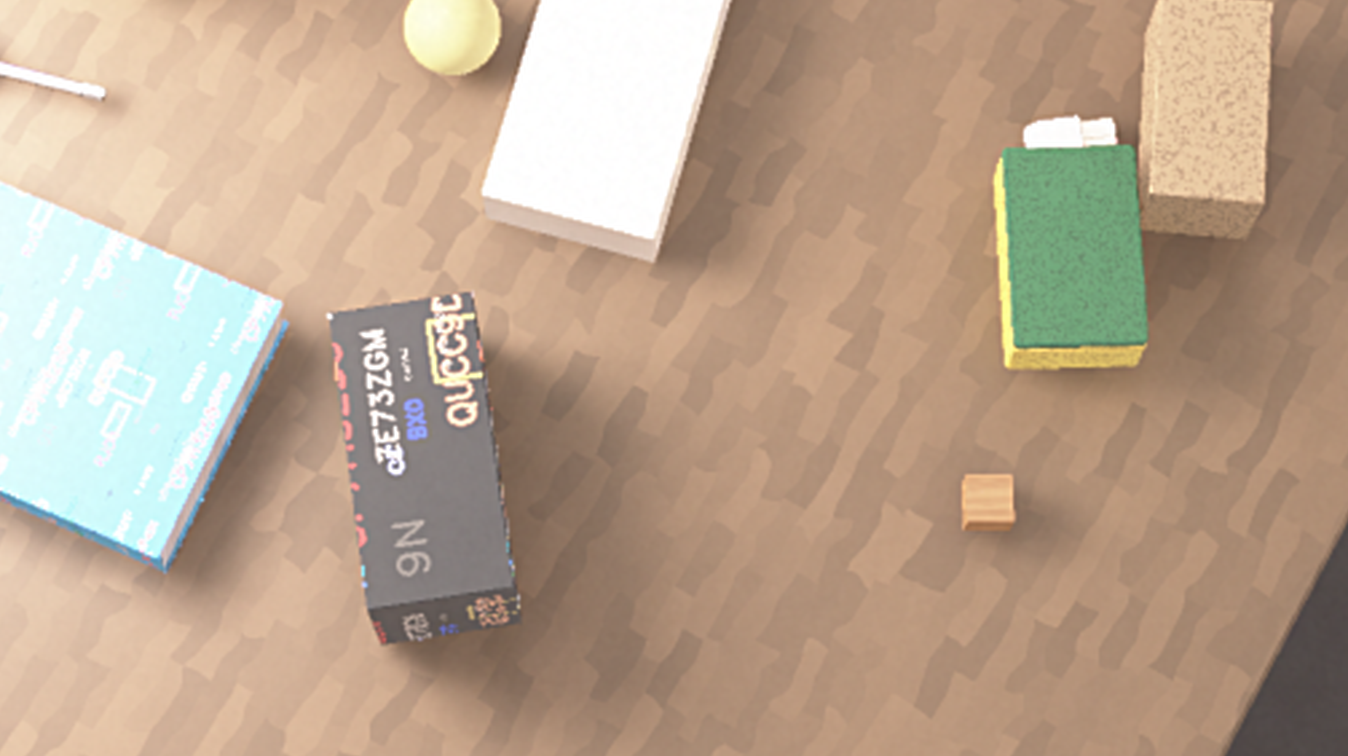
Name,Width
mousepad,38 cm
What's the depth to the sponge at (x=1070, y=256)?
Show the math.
True span ~ 9.7 cm
Edge pixels: (1064, 145), (1077, 364)
Apparent span = sqrt((1077 - 1064)**2 + (364 - 145)**2) = 219 px
Focal length ~ 3630 px
Distance from the camera = focal length * true span / apparent span = 3630 * 9.7 / 219 = 160.8 cm
